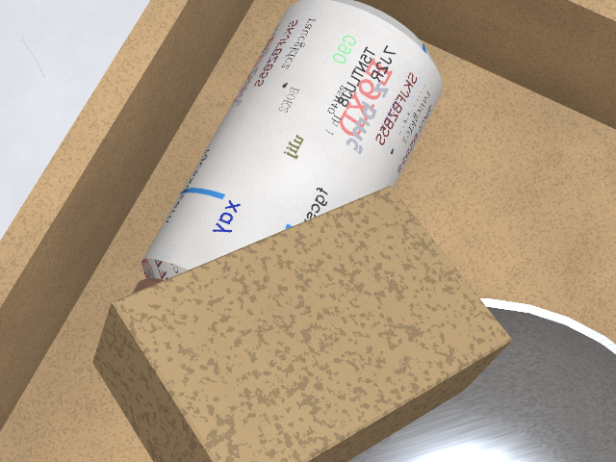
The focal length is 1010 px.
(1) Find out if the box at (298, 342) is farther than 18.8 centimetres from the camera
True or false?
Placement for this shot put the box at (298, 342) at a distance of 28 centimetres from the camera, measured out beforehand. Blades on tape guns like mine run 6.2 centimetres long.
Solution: true
